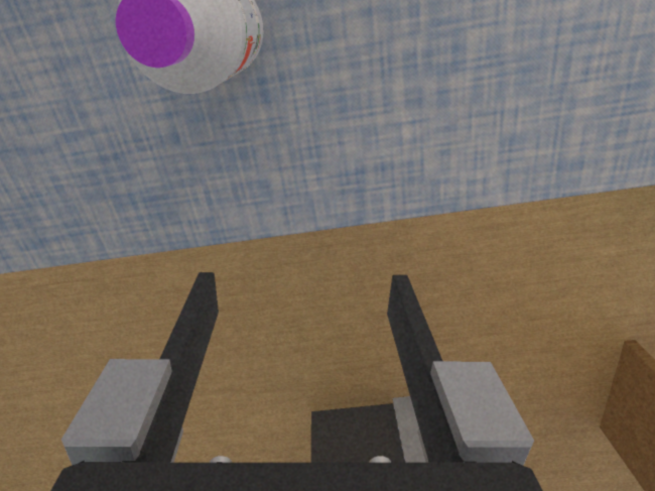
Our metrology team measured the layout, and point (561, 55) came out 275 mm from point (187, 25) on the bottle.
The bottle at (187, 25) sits 168 mm from the camera.
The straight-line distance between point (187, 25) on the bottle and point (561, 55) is 275 mm.
